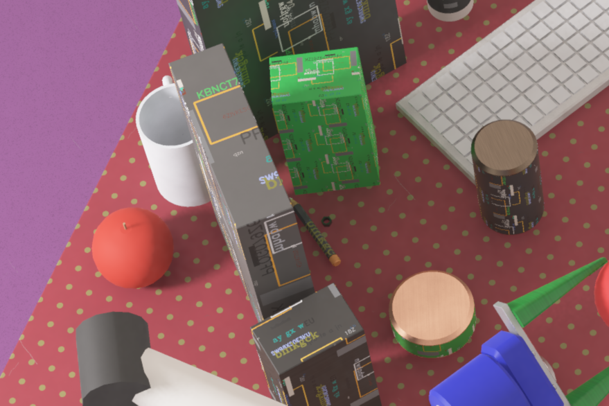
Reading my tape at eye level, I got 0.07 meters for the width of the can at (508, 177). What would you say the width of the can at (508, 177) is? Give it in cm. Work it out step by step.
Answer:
Actual span = 7.0 cm, as given
Answer: 7.0 cm
